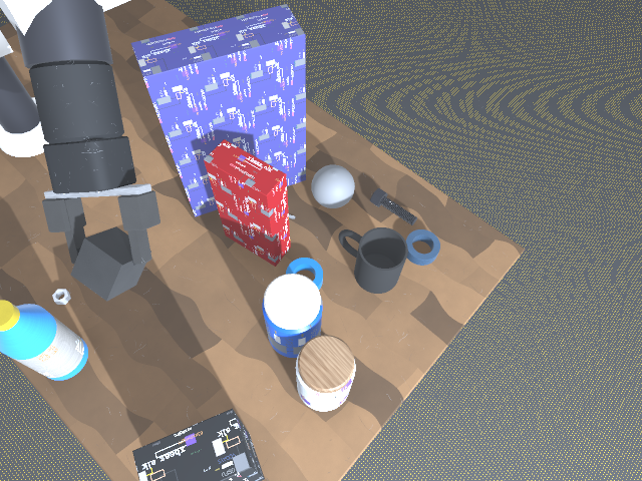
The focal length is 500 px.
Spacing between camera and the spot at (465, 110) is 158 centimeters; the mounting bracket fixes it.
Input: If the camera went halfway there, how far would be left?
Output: 79 centimeters
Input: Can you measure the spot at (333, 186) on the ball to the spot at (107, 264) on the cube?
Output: 30 centimeters
